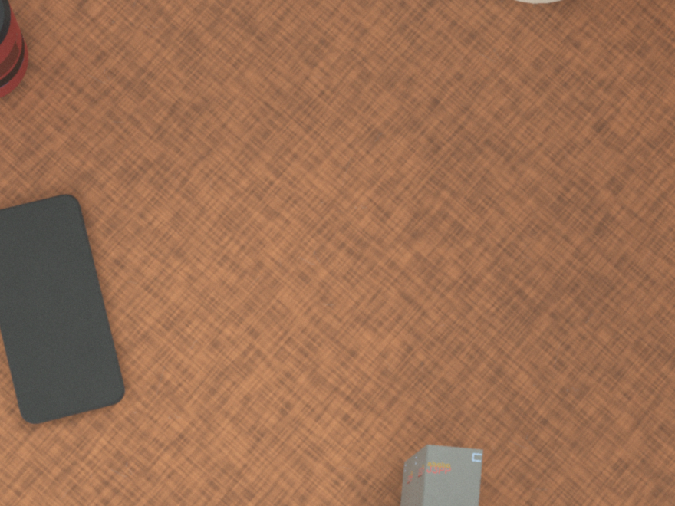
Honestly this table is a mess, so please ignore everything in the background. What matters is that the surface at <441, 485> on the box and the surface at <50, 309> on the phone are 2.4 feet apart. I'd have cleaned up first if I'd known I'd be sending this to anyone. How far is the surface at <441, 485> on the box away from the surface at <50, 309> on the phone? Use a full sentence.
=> Between the surface at <441, 485> on the box and the surface at <50, 309> on the phone, the distance is 2.4 feet.
